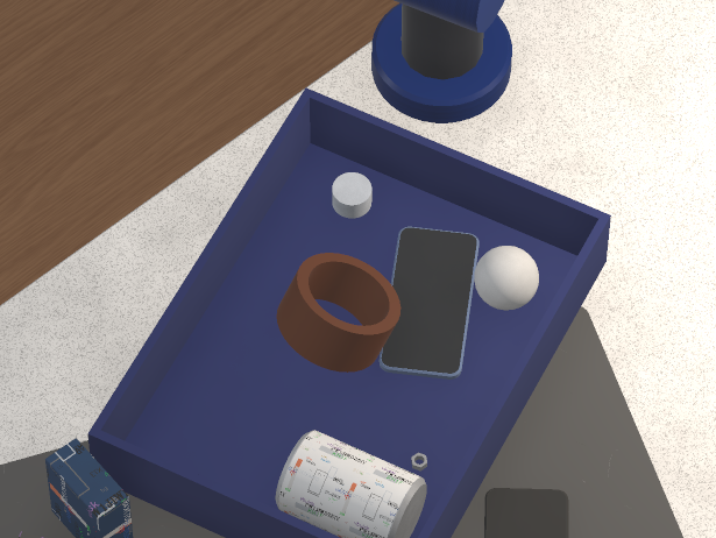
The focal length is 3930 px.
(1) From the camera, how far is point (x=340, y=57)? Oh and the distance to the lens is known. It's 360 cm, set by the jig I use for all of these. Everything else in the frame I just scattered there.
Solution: 360 cm
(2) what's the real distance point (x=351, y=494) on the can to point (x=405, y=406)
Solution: 11 cm
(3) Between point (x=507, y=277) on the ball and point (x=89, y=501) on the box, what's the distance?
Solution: 32 cm
